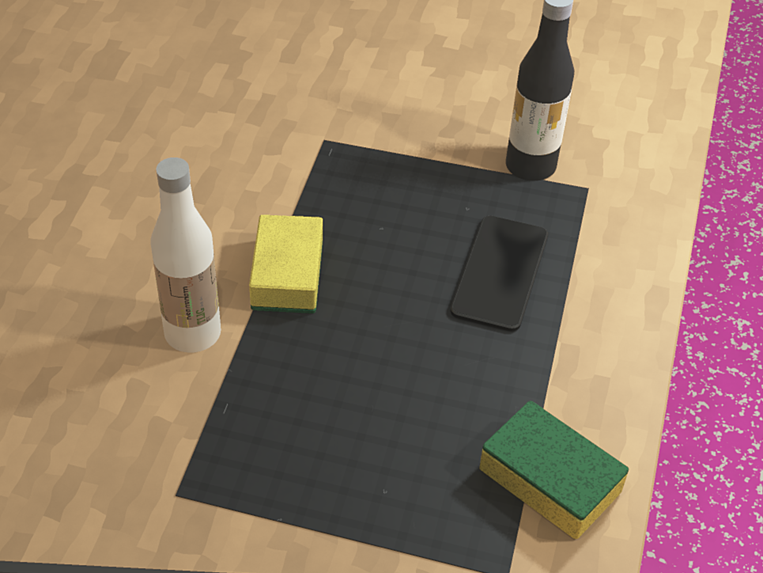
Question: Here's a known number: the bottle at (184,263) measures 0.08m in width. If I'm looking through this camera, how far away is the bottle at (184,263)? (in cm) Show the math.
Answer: Real size ~ 8.0 cm (your figure)
Edges: (152, 259), (213, 250)
Apparent size = sqrt((213 - 152)**2 + (259 - 250)**2) = 62 px
Focal length ~ 1260 px
Depth = focal length * real size / apparent size = 1260 * 8.0 / 62 = 162.6 cm
